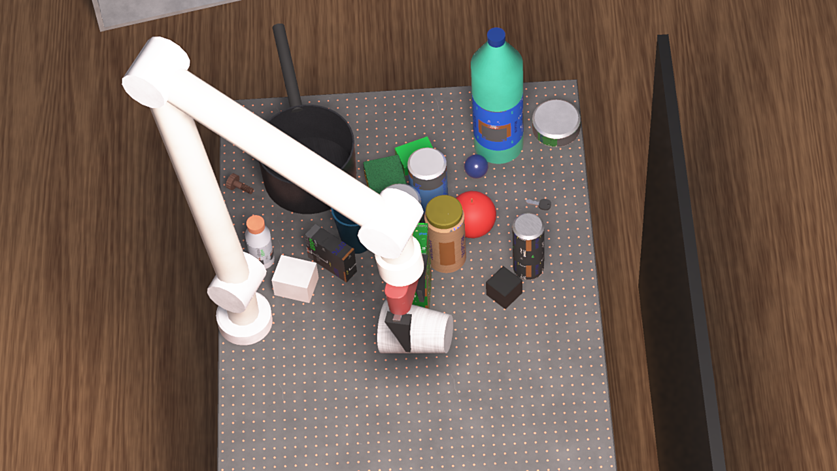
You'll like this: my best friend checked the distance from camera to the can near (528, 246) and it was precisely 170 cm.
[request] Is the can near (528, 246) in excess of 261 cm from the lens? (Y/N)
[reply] N
